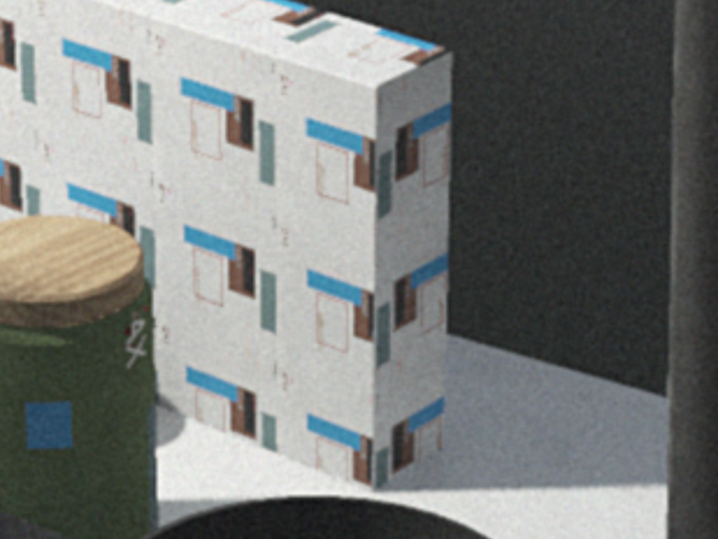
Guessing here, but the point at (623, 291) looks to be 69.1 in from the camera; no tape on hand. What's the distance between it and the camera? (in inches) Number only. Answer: 72.1
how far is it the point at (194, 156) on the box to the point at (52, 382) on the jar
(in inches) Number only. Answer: 6.8
